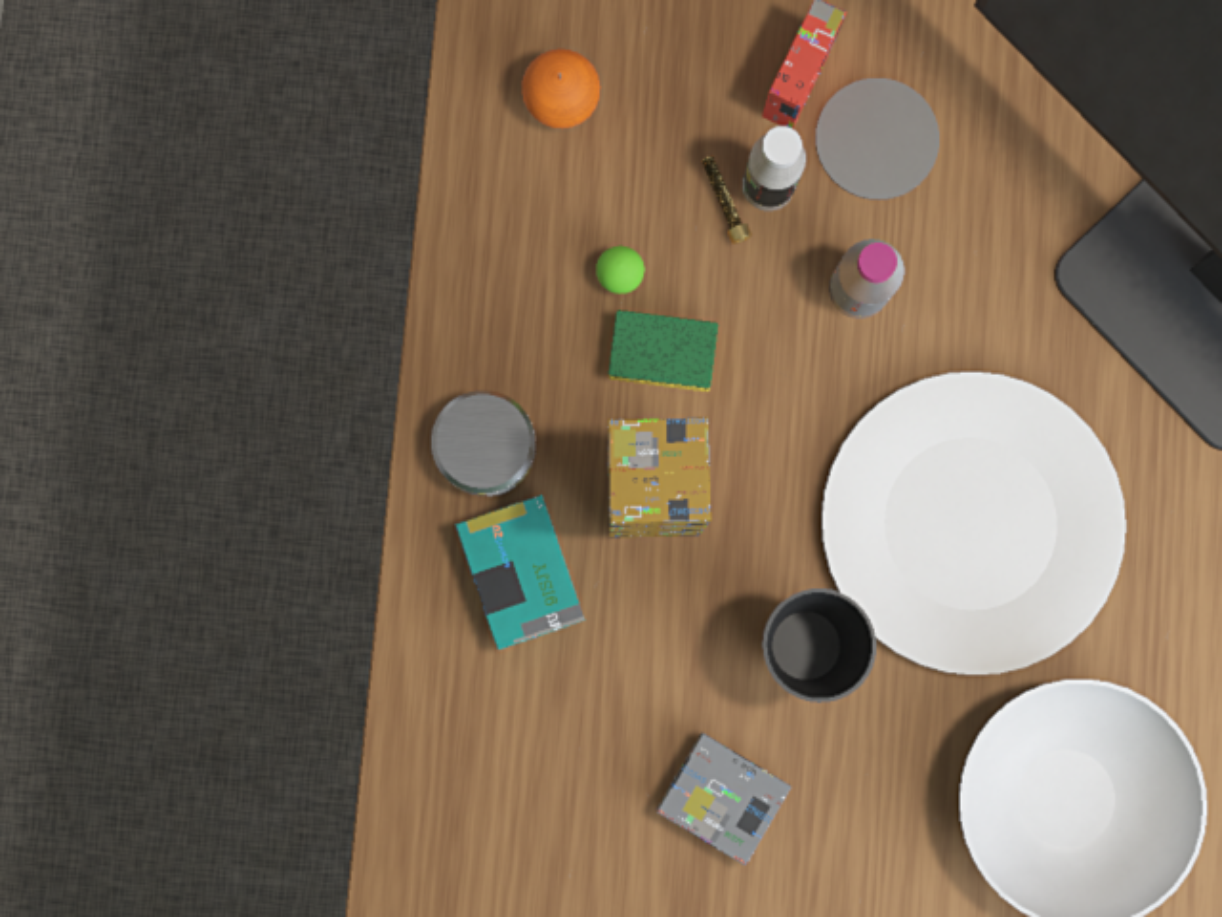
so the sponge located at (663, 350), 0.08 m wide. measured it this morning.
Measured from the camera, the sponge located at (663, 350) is 1.54 m away.
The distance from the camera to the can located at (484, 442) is 1.52 m.
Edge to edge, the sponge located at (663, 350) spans 0.08 m.
